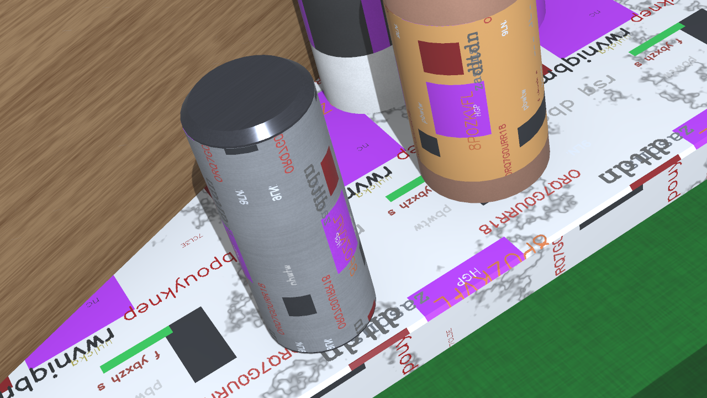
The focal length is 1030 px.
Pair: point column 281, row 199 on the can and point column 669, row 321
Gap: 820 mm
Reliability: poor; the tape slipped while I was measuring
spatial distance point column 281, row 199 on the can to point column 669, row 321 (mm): 908
